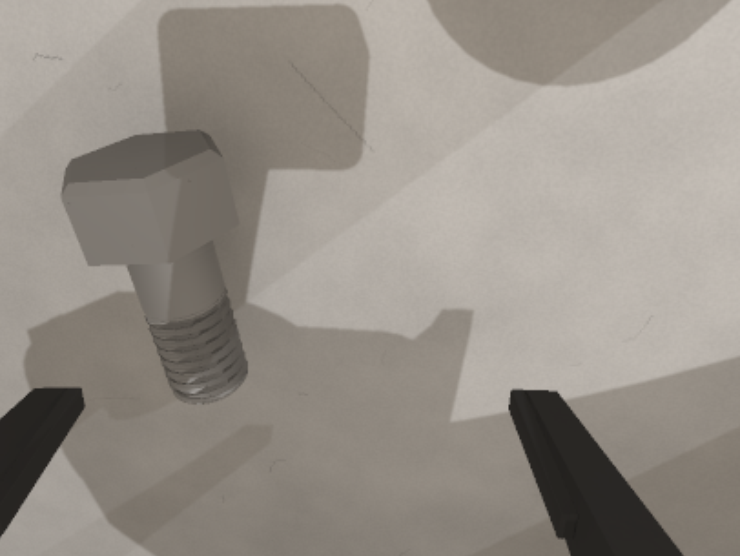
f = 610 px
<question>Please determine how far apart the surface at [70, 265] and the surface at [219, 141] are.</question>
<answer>0.06 meters</answer>
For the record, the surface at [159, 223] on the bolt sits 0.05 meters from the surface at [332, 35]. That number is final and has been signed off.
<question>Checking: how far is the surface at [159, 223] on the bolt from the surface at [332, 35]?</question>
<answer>0.05 meters</answer>
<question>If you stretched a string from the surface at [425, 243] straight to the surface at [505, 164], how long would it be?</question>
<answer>0.026 meters</answer>
